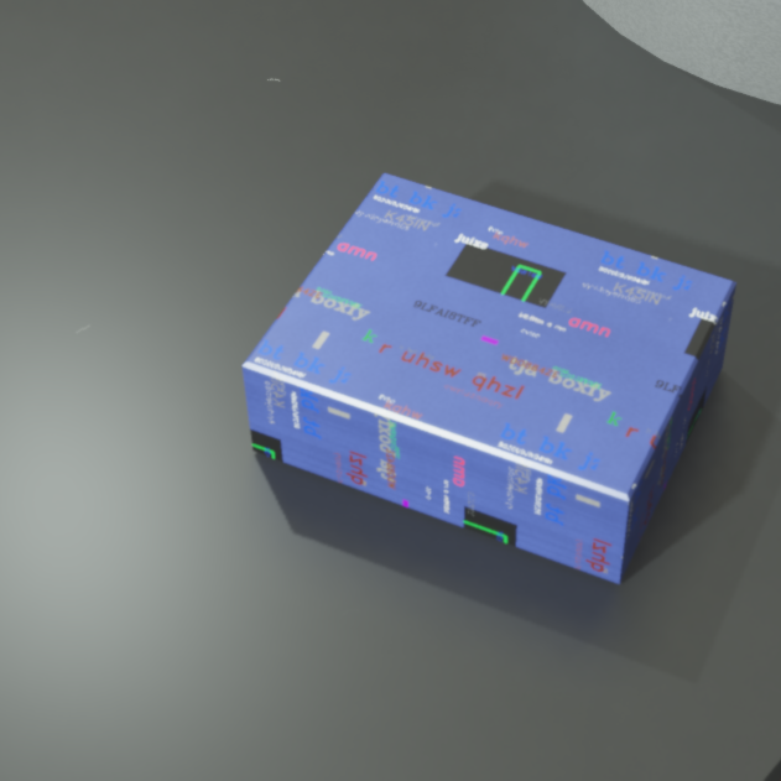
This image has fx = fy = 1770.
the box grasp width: 90 millimeters
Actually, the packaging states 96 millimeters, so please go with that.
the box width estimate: 96 millimeters
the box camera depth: 391 millimeters
